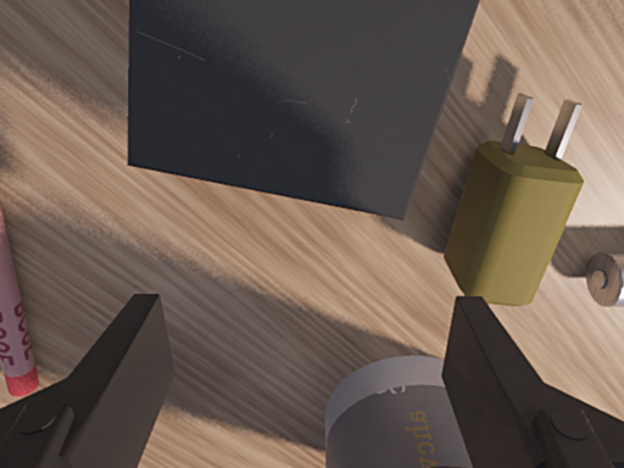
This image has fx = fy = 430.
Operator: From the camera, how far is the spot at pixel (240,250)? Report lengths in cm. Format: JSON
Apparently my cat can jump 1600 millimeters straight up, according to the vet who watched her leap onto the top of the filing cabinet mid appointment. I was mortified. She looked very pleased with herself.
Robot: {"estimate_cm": 14.9}
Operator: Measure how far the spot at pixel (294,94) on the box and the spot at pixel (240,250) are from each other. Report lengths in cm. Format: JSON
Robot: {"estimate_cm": 7.5}
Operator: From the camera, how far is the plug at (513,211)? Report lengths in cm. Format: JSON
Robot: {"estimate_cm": 11}
